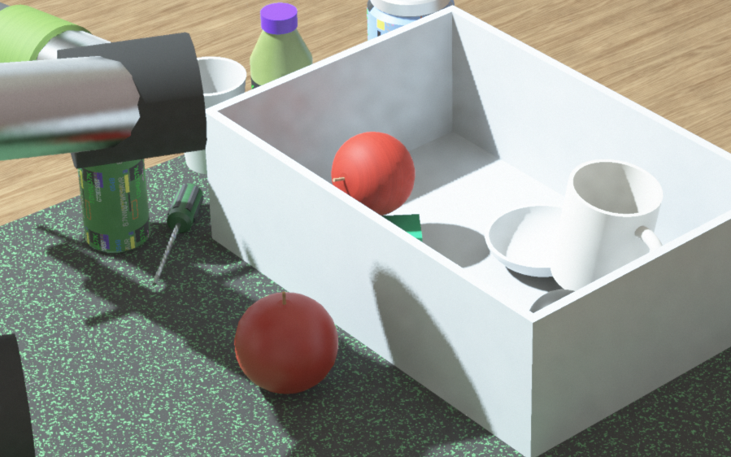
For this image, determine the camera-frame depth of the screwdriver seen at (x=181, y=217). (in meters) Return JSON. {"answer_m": 1.94}
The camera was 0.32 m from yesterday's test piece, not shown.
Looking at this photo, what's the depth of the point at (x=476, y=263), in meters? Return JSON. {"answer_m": 1.9}
